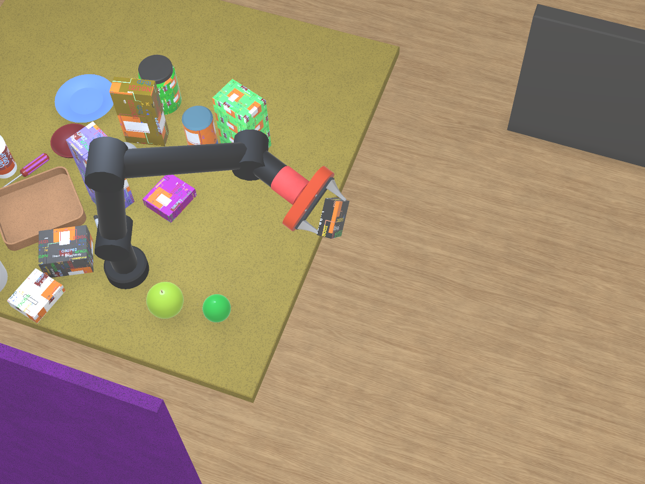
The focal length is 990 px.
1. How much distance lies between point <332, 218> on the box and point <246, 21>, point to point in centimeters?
77 cm
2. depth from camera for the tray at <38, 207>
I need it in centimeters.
213 cm
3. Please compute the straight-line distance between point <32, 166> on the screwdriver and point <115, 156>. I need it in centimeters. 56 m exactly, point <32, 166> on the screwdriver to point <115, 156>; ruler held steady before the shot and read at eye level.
That 56 m doesn't fit this picture. I'd estimate 56 cm.
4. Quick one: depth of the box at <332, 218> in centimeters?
182 cm
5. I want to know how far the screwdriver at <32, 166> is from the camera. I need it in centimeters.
217 cm
